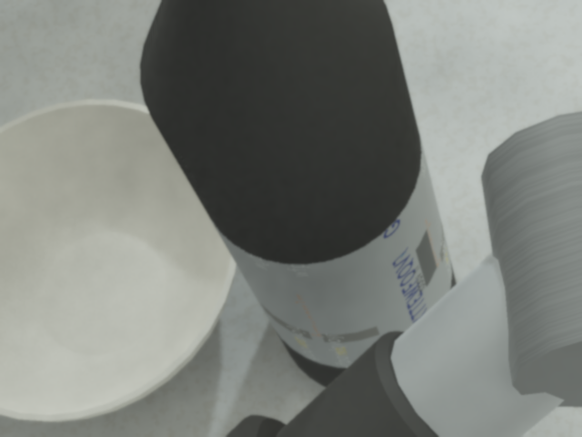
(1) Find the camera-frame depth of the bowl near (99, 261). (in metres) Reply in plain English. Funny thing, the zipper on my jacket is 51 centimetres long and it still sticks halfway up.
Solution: The camera is separated from the bowl near (99, 261) by 0.719 meters.
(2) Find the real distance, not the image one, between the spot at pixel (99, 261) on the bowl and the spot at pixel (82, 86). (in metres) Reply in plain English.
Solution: The Euclidean distance from the spot at pixel (99, 261) on the bowl to the spot at pixel (82, 86) measures 0.109 meters.
